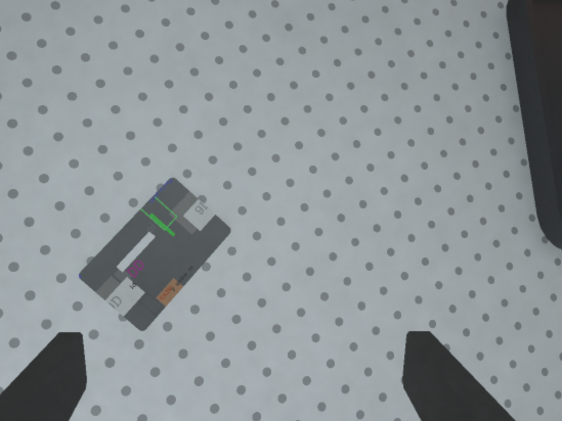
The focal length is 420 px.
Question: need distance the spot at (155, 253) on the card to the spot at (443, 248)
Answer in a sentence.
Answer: My estimate is 0.209 meters.

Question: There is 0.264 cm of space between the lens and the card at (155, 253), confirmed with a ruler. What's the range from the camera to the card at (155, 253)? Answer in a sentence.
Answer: 0.264 cm can't be right. It looks like about 0.264 meters.

